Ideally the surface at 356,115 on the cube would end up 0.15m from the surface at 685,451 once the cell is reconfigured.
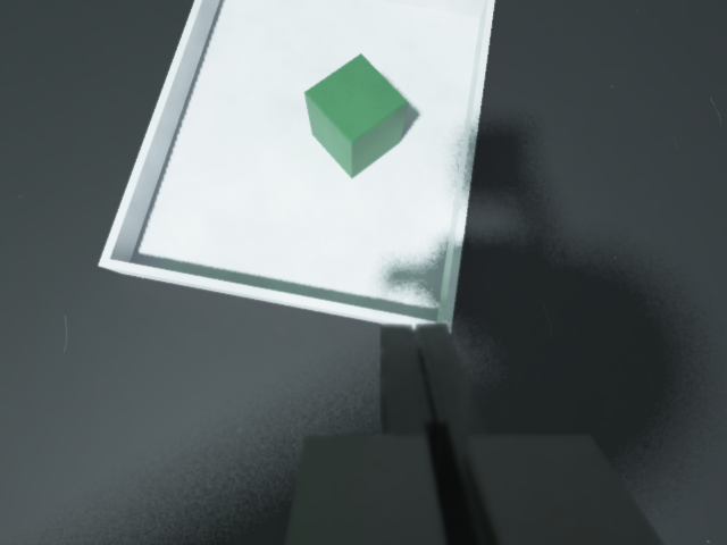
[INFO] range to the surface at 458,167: 0.196m.
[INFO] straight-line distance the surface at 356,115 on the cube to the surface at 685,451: 0.226m.
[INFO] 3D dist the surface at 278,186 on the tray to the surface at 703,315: 0.236m.
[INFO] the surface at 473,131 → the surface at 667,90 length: 0.136m.
